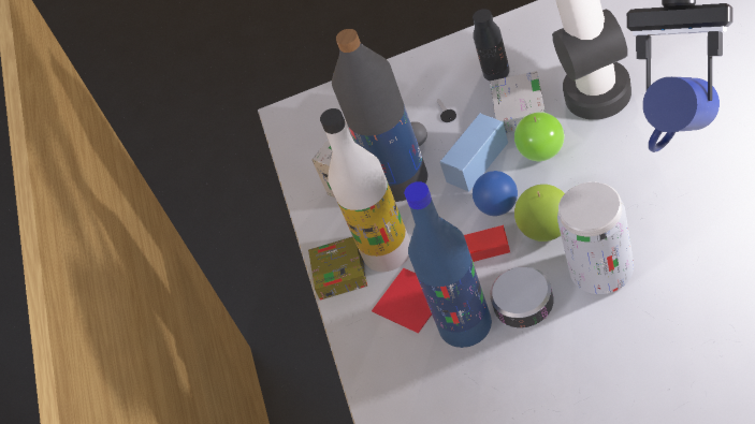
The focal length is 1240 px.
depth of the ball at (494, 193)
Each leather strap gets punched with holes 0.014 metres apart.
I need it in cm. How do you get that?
True size ≈ 6.4 cm
Edge pixels: (473, 193), (517, 193)
Size in the image = 517 − 473 = 44 px
Depth = focal length × true size / size in the image = 1240 × 6.4 / 44 = 180.4 cm
